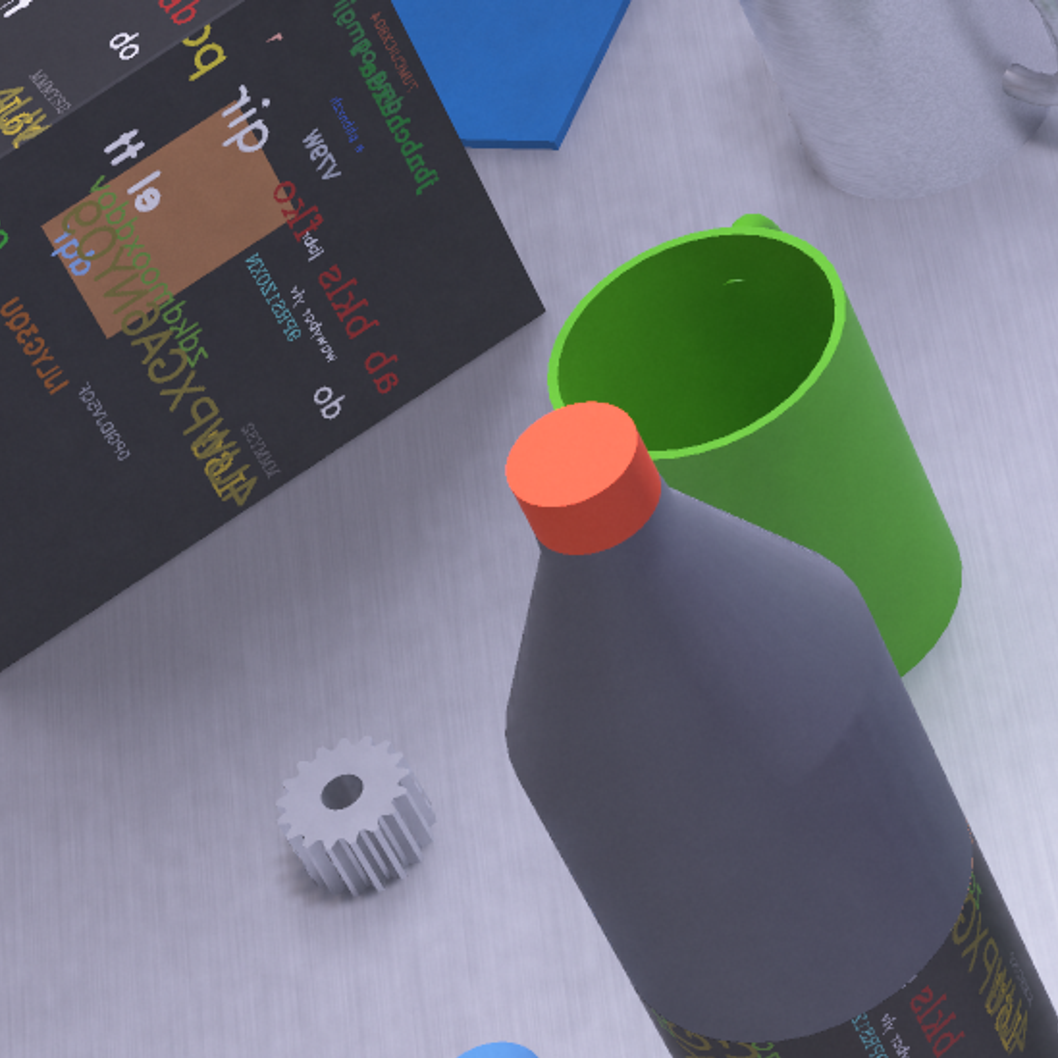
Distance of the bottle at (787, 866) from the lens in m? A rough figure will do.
1.17
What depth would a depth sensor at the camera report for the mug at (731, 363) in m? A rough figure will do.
1.5
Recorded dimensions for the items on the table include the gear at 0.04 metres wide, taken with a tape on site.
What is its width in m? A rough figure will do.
0.04
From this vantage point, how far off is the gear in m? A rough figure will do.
1.46
